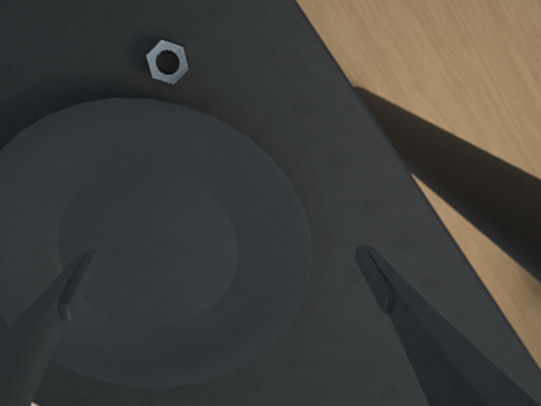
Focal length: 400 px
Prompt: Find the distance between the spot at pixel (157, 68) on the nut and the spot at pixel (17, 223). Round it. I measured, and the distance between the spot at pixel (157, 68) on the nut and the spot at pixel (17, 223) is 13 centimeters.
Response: The answer is 13 centimeters.

